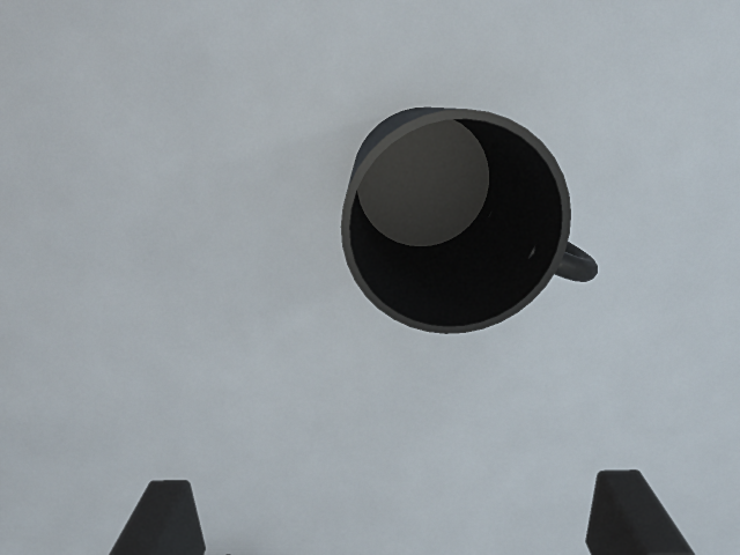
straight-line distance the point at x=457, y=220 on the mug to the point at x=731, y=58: 16.6cm
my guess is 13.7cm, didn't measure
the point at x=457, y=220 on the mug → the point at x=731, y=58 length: 16.6cm
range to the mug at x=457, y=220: 28.3cm
